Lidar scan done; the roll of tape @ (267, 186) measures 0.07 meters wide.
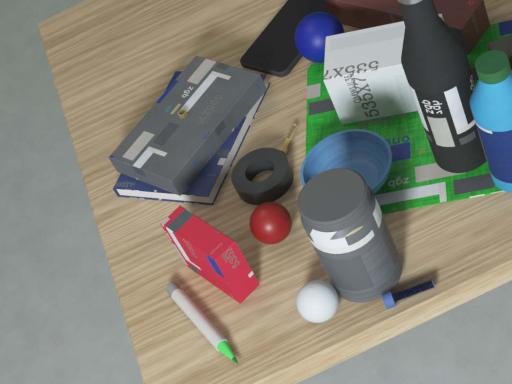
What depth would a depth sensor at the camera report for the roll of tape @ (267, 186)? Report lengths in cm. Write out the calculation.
True size = 7.0 cm, as given
Edge pixels: (236, 189), (289, 163)
Size in the image = sqrt((289 - 236)^2 + (189 - 163)^2) = 59 px
Focal length: about 1250 px
Depth = focal length * true size / size in the image = 1250 * 7.0 / 59 = 148.3 cm
